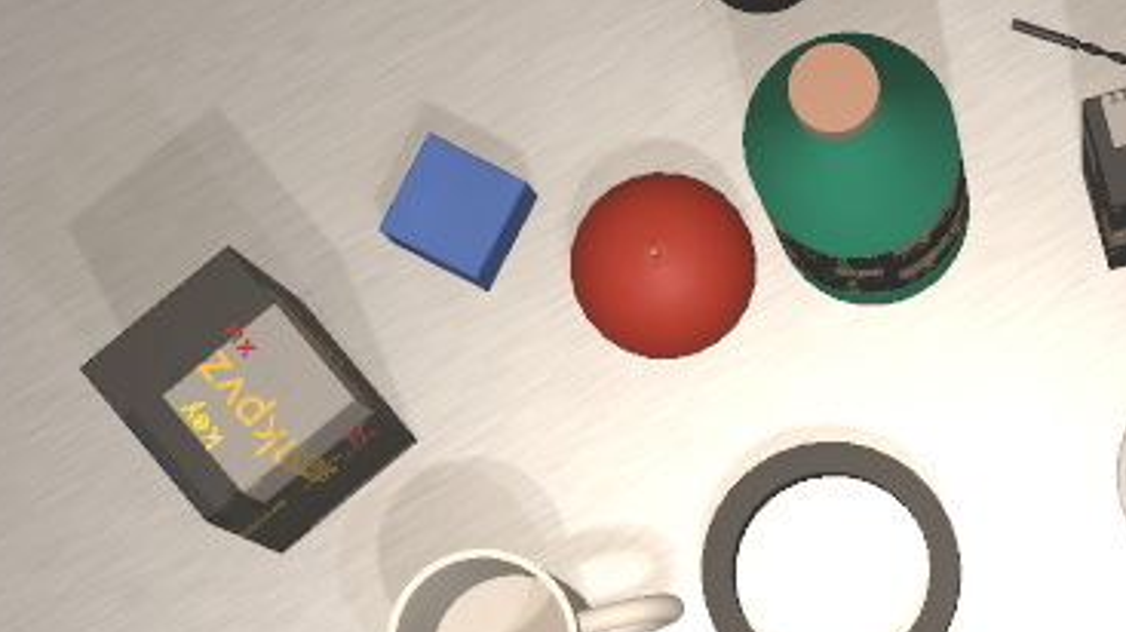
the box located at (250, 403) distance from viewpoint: 1.83 m
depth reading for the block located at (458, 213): 1.96 m
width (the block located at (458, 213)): 0.05 m
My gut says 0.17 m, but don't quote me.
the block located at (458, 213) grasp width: 0.05 m
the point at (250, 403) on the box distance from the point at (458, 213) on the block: 0.16 m
